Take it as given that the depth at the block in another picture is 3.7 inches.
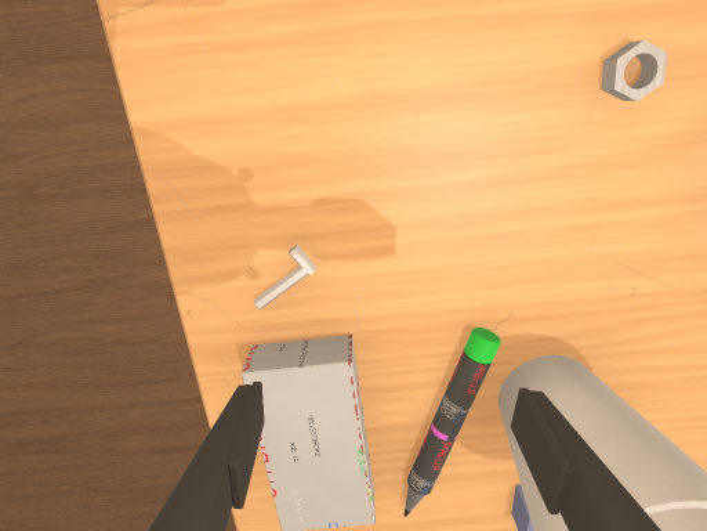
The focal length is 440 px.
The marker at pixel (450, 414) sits 9 inches from the camera.
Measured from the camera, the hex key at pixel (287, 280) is 8 inches away.
